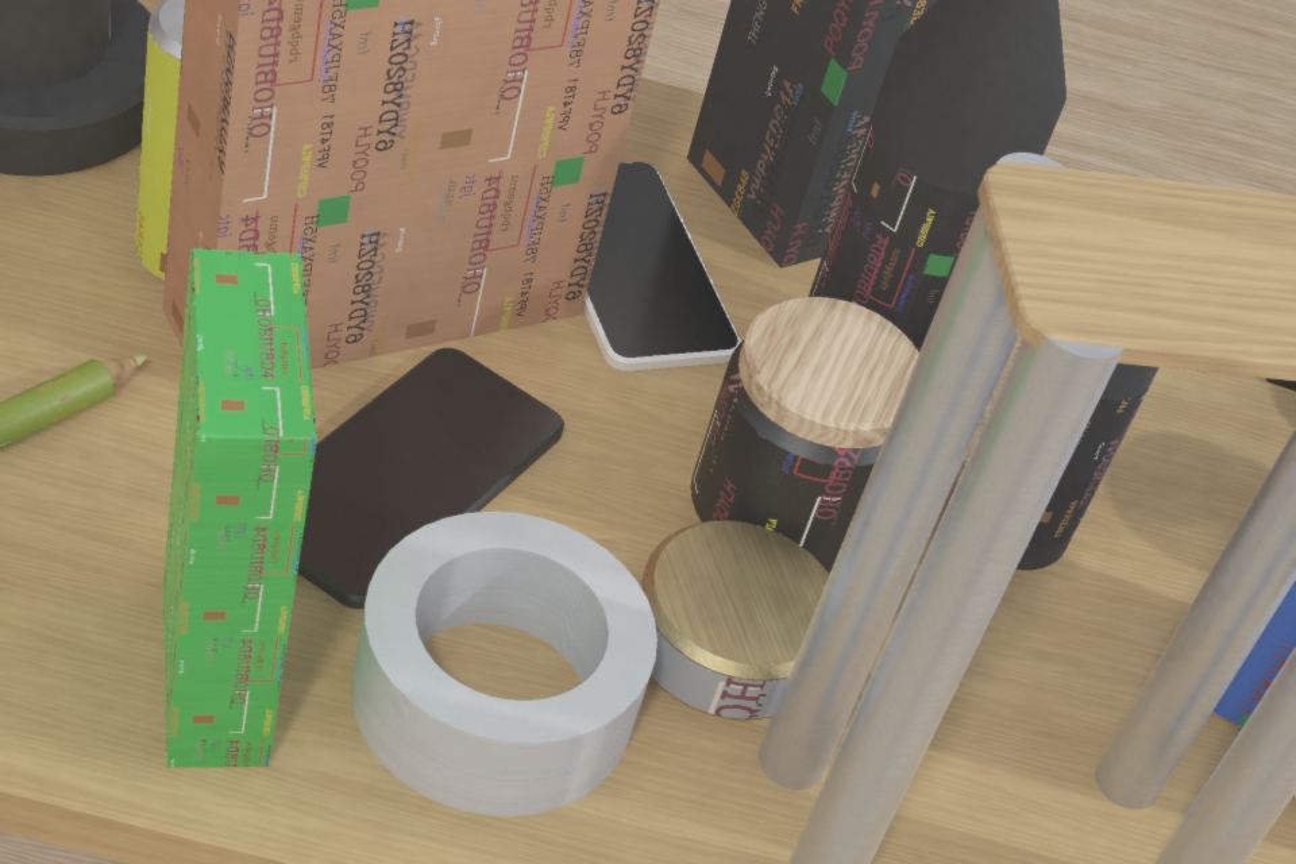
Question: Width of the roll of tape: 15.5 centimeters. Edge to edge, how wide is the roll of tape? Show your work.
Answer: Actual span ≈ 15.5 cm (given)
Answer: 15.5 cm
